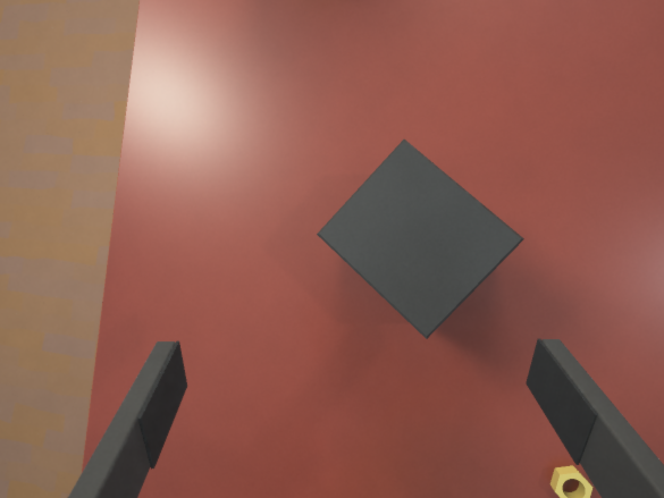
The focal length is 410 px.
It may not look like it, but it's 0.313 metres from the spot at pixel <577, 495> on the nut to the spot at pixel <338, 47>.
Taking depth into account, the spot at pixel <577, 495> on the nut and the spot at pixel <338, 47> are 0.313 metres apart.
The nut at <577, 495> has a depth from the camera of 0.235 metres.
